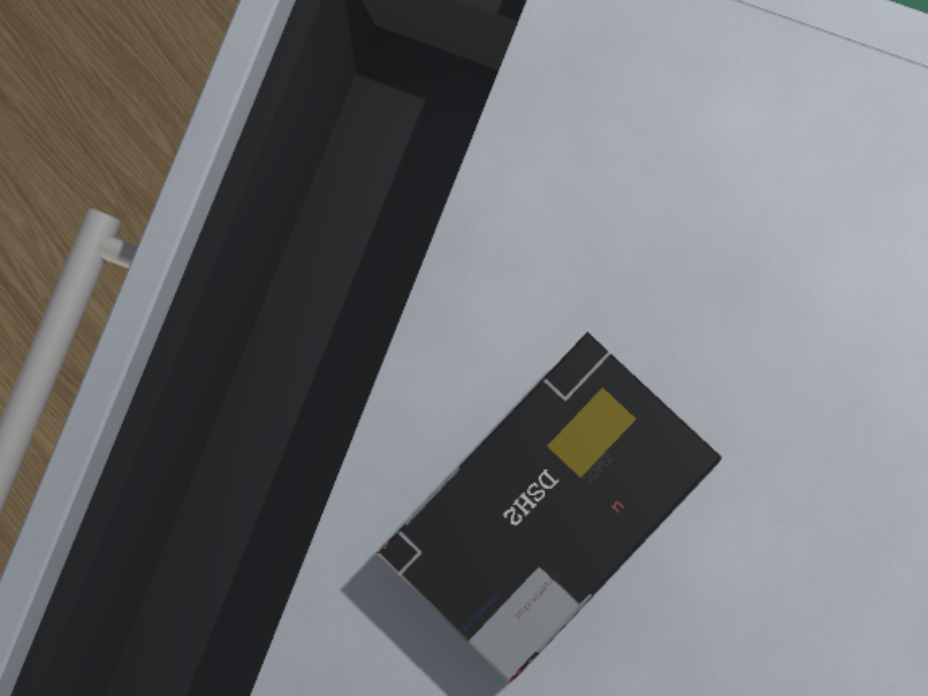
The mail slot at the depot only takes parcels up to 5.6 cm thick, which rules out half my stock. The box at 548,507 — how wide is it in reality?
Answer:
approximately 5 cm
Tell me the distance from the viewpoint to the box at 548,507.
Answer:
approximately 32.6 cm
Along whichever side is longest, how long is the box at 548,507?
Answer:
approximately 8.1 cm
